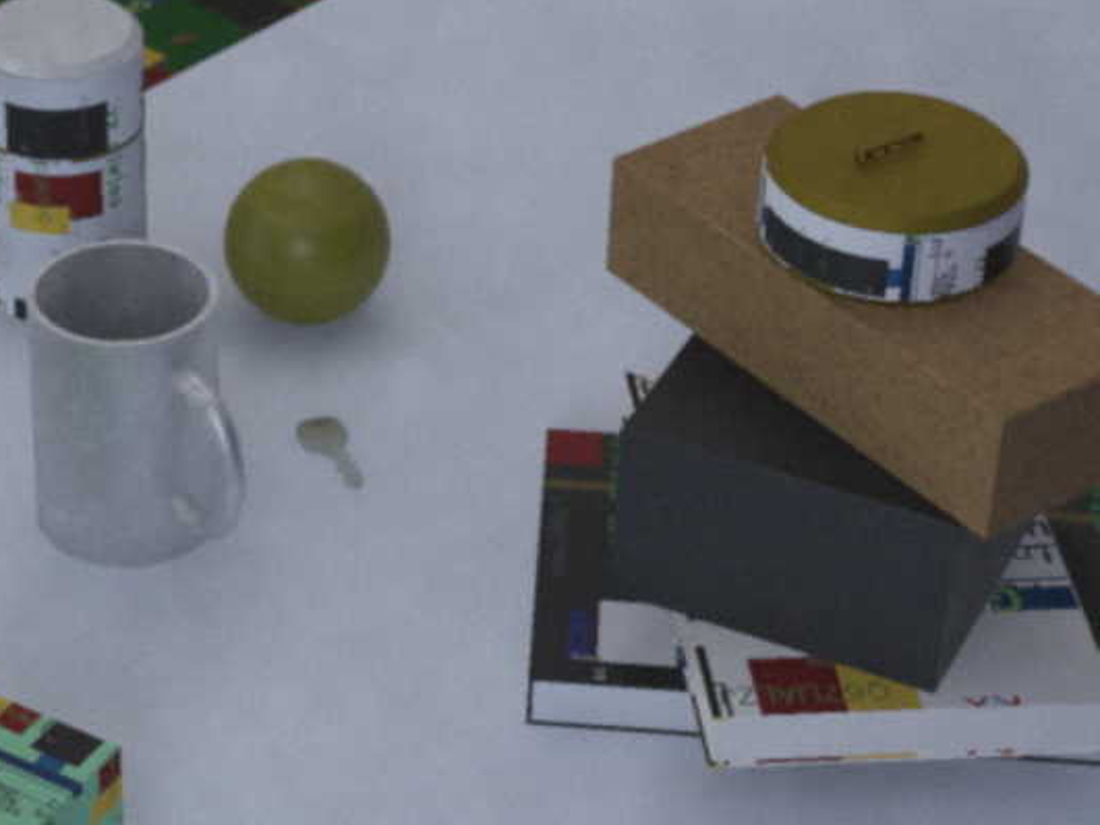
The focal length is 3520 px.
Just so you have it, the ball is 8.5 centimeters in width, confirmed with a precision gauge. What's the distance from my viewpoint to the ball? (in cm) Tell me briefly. It's 178.5 cm away.
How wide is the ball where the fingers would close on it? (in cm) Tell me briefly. Using the given value, 8.5 cm.
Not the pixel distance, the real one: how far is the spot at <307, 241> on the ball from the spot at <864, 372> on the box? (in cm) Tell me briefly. Straight line: 38.5 cm.
